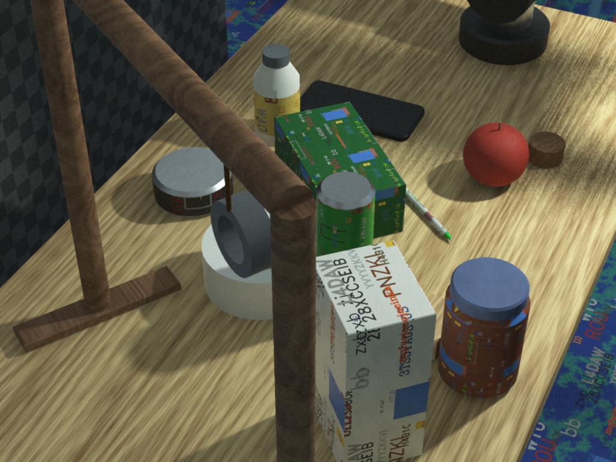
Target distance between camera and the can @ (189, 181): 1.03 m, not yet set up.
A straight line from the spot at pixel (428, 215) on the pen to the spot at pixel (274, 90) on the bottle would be 0.22 m long.
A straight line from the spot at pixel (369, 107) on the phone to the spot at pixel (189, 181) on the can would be 0.26 m long.
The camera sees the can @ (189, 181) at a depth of 1.18 m.
